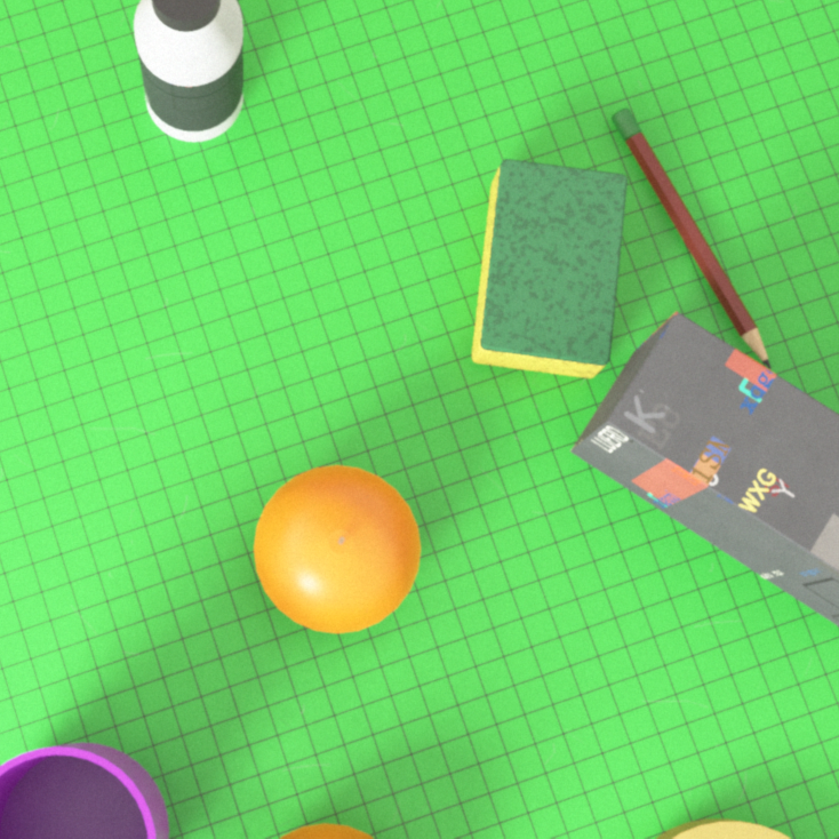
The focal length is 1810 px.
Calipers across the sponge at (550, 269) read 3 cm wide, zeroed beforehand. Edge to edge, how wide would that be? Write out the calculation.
Real span = 3.0 cm, as given
No estimate is needed, so the answer is 3.0 cm.
